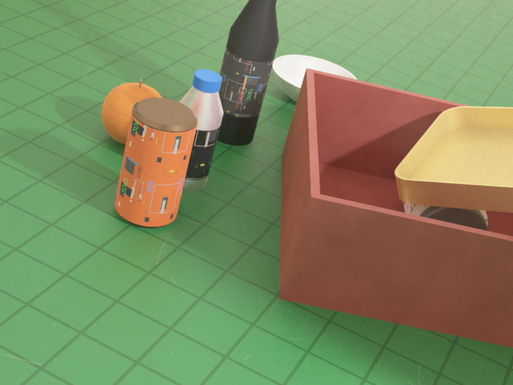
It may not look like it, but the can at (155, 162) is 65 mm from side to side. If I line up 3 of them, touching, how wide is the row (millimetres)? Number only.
195
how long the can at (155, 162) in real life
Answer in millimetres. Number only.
133
